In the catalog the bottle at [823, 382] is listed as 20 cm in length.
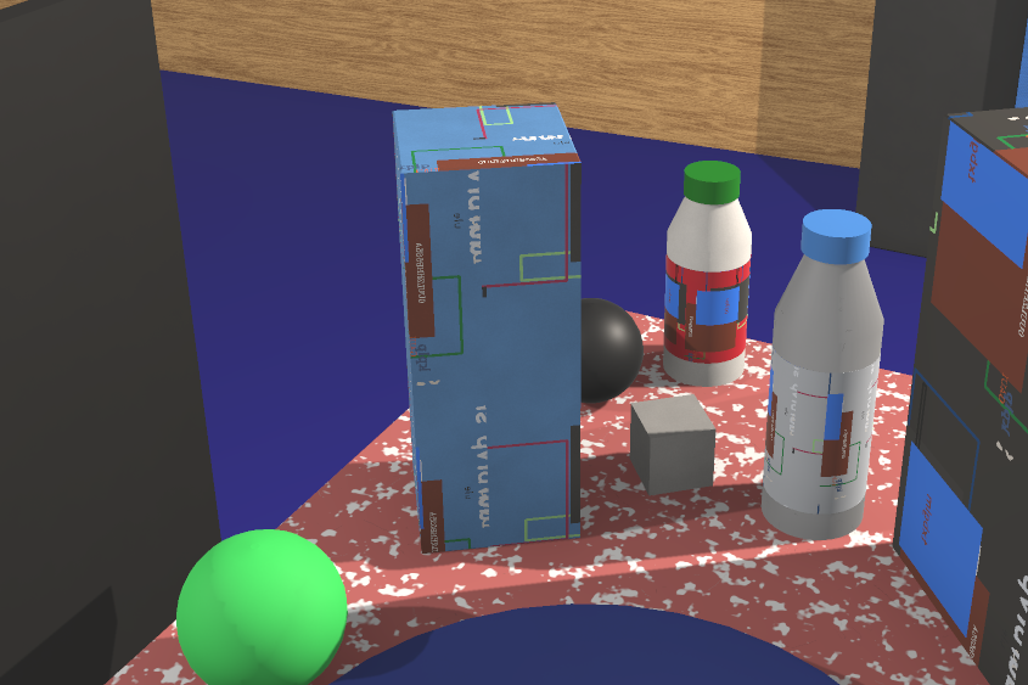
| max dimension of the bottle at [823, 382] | 20 cm. |
